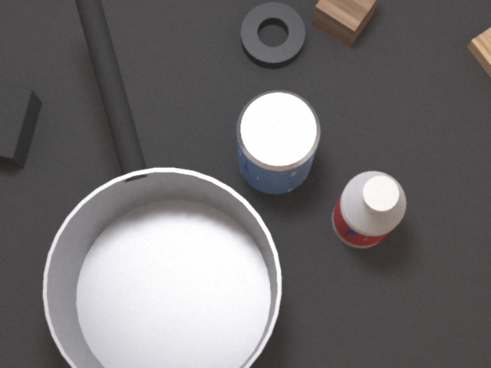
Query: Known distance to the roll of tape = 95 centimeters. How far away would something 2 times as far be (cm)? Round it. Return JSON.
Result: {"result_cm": 190}
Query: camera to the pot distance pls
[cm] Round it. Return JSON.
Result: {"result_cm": 91}
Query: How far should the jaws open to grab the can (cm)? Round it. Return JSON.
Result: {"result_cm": 8}
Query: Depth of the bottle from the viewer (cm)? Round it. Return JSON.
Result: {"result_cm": 79}
